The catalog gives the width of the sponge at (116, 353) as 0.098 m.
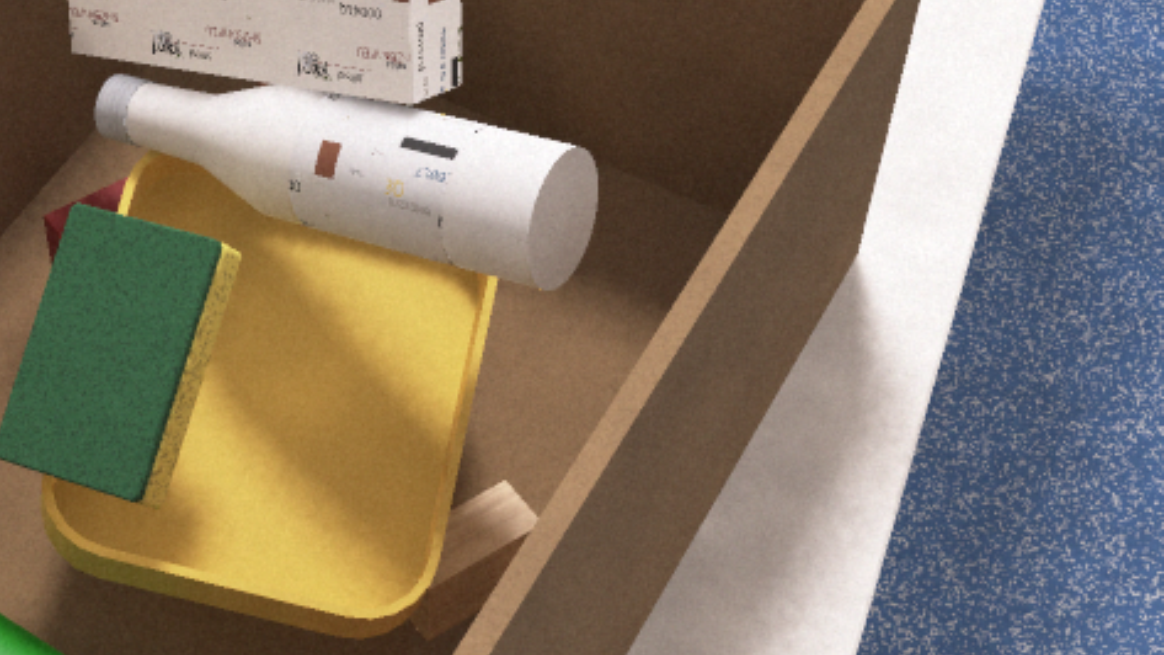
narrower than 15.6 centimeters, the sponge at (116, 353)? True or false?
True
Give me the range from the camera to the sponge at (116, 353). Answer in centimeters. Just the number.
122.4
